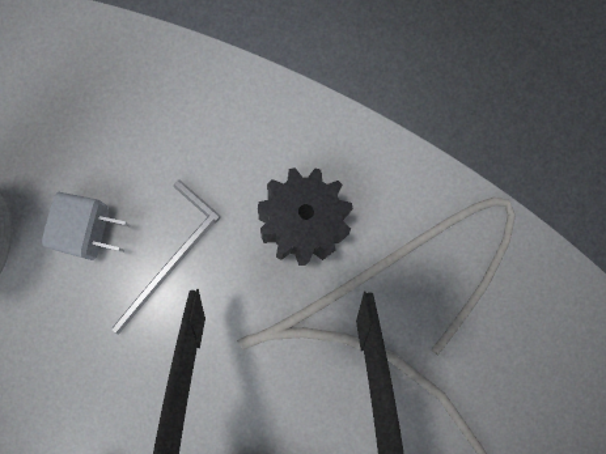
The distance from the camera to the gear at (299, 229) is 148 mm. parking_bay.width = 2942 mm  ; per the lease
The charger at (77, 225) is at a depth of 143 mm.
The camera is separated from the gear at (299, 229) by 148 mm.
